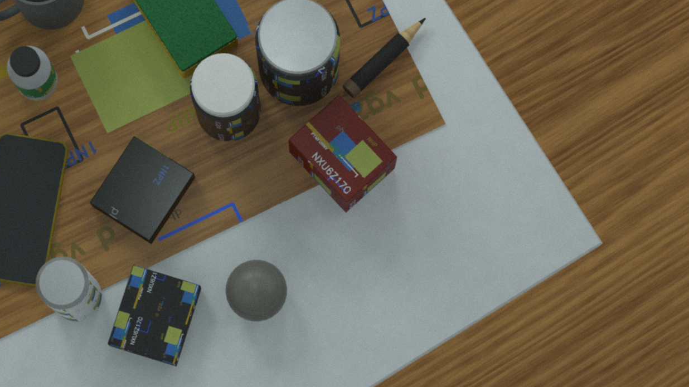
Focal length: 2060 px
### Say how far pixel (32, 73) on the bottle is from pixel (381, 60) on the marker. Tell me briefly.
It comes to 0.37 meters.

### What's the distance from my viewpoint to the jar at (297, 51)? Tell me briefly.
That's 2.07 meters.

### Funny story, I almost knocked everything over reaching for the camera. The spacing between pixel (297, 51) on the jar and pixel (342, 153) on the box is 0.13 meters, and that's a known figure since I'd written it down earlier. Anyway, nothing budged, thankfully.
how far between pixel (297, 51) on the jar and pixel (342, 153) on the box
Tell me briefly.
You said it's 0.13 meters.

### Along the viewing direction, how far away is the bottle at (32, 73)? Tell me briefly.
The camera is 2.15 meters from the bottle at (32, 73).

